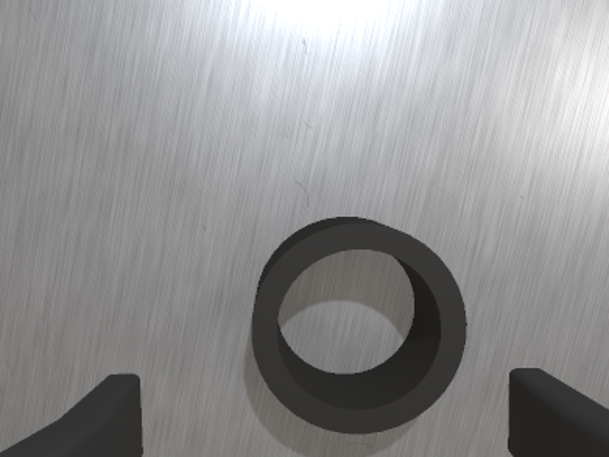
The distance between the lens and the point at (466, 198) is 29.8 cm.
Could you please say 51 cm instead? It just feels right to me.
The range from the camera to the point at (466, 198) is 29.8 cm.
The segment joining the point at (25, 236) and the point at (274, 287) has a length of 14.5 cm.
